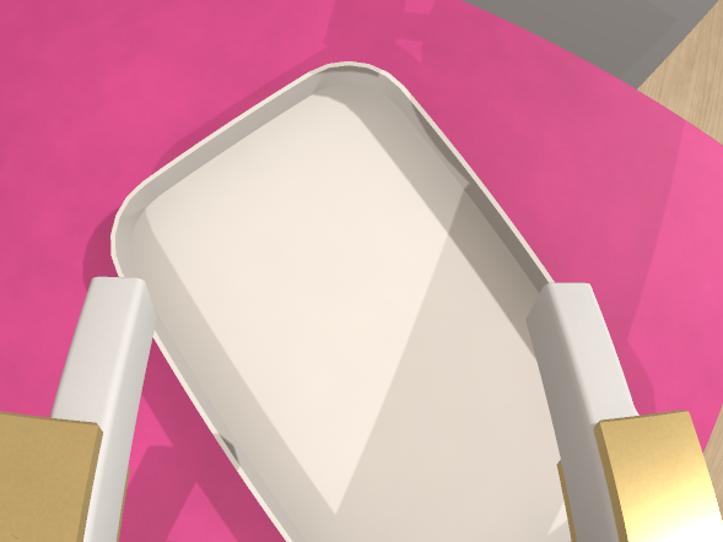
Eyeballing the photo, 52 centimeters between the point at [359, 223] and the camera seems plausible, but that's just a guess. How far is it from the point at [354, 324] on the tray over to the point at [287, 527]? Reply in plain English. Straight-line distance, the point at [354, 324] on the tray to the point at [287, 527]: 9.4 centimeters.
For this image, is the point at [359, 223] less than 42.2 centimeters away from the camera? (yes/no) yes
